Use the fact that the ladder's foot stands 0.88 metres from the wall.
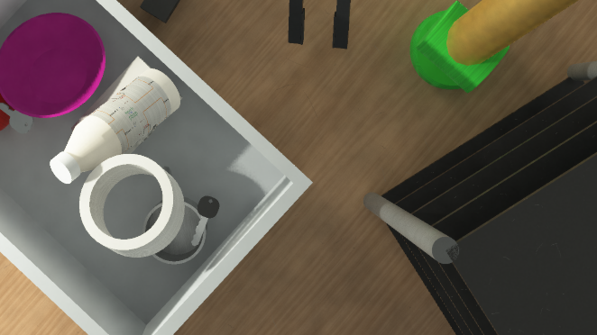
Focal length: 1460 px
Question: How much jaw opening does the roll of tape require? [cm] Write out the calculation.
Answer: Distance from the camera ≈ 146.8 cm
Edge pixels: (87, 178), (177, 232)
Size in pixels = √((177 - 87)² + (232 - 178)²) = 105 px
Actual size = distance from the camera × size in pixels / focal length = 146.8 × 105 / 1460 = 10.6 cm
